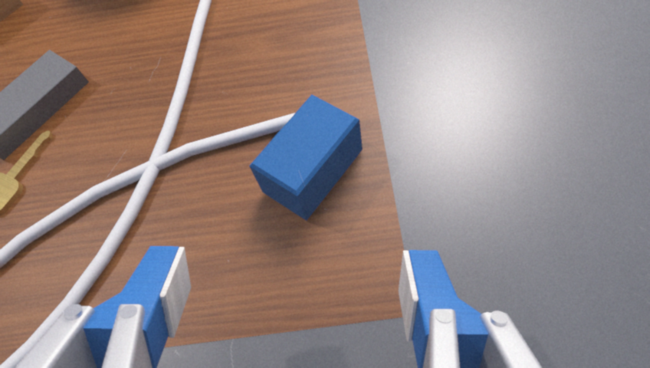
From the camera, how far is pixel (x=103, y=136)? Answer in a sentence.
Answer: I'd estimate 0.274m.
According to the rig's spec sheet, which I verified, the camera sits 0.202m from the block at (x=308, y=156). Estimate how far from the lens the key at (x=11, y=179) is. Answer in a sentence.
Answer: That's 0.244m.
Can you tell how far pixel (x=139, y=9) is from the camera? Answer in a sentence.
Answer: The depth is 0.296m.
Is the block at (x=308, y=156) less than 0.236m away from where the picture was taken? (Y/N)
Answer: Y
